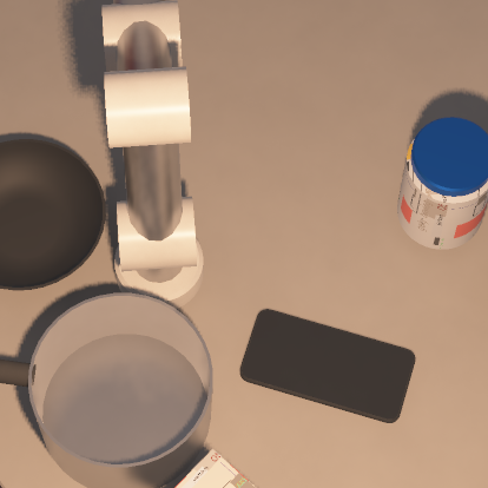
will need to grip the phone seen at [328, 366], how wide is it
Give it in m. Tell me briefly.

I'd say 0.08 m.

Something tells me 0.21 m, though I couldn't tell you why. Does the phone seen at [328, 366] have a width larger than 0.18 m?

No

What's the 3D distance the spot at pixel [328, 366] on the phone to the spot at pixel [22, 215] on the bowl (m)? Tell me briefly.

Close to 0.34 m.

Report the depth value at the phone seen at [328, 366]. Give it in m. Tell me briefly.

The depth is 1.84 m.

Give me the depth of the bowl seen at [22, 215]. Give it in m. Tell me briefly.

Around 1.92 m.

